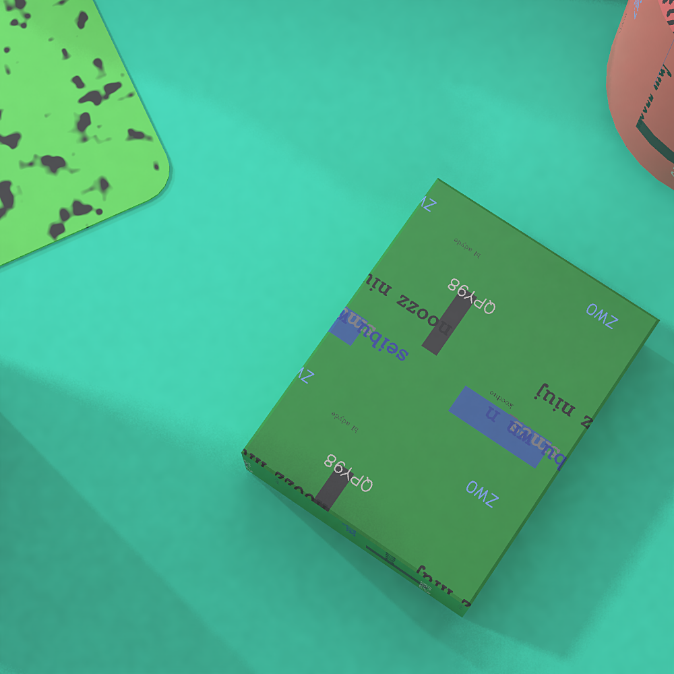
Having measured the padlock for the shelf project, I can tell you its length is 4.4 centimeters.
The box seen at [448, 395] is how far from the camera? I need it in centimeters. 43.6
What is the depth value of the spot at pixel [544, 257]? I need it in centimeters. 44.6
